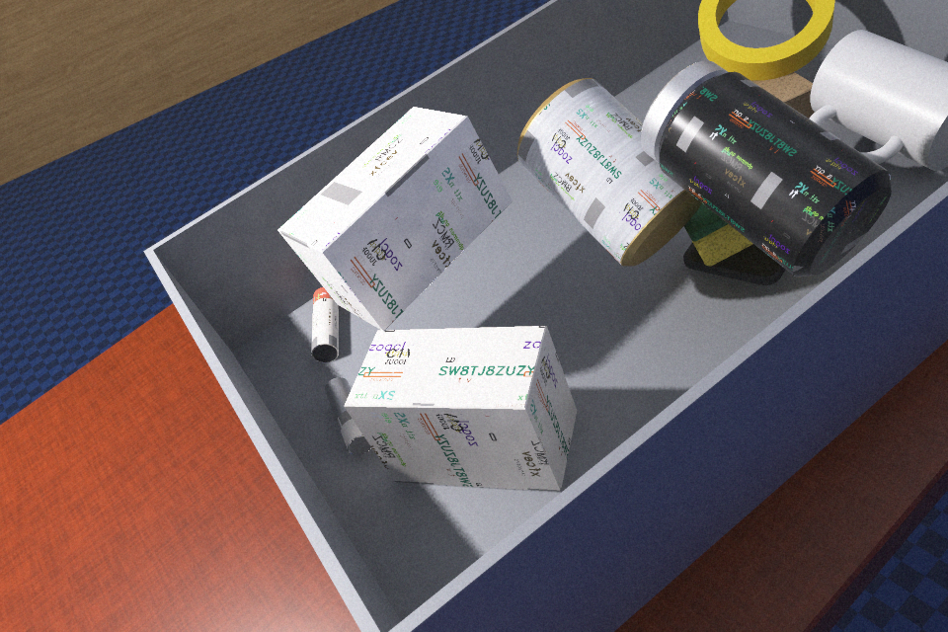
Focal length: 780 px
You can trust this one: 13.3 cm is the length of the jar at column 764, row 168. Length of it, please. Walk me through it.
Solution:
Real size = 13.3 cm (given)
No estimate is needed, so the answer is 13.3 cm.
